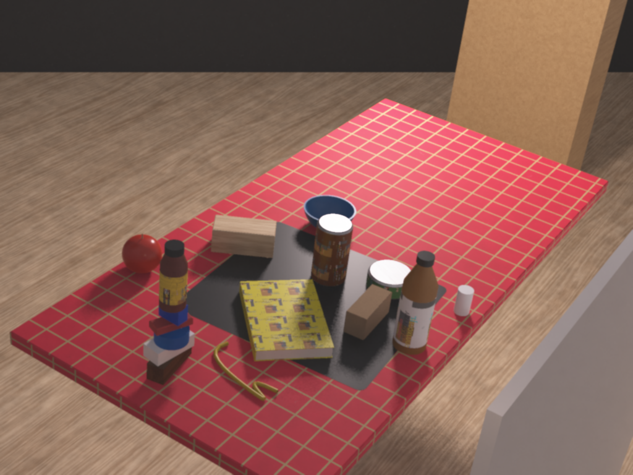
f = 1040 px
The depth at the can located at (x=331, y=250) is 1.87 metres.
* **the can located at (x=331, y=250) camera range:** 1.87 metres.
